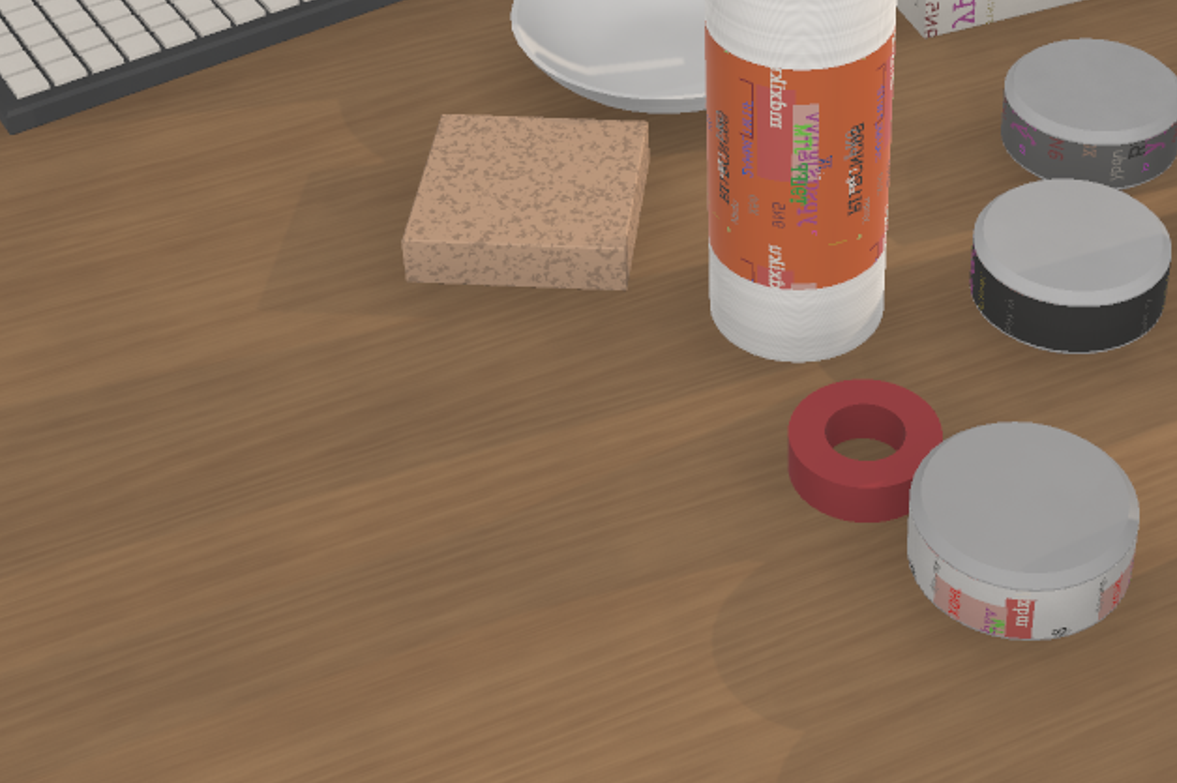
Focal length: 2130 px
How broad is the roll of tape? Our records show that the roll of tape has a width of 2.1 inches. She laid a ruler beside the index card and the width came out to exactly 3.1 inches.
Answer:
2.1 inches.
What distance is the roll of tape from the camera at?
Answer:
About 32.9 inches.
